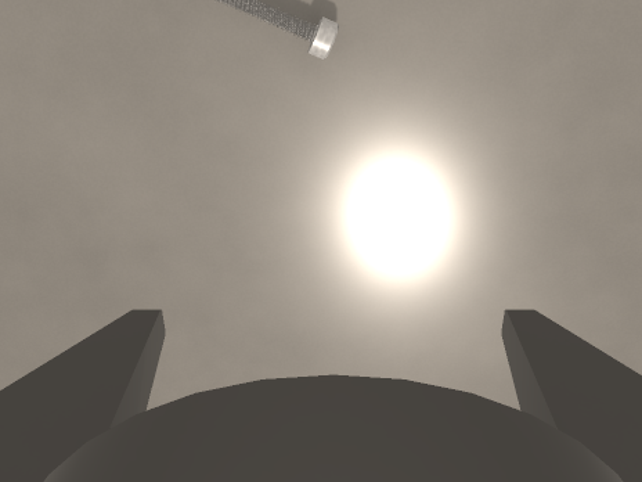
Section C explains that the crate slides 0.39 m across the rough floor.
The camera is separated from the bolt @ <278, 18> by 0.208 m.
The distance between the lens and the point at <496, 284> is 0.266 m.
